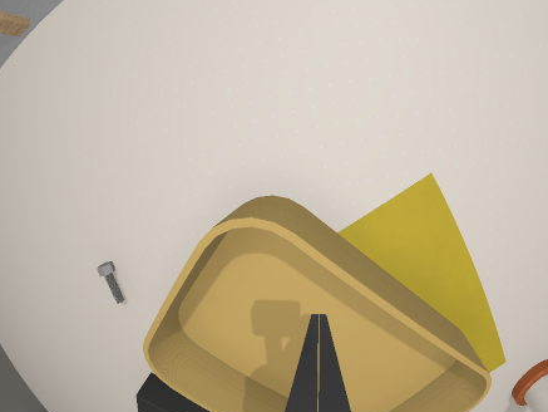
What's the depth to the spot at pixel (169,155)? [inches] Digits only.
9.2

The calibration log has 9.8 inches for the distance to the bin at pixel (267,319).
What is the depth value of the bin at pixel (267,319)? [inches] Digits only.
9.8

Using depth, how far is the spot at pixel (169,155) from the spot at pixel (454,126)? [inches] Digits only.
9.7

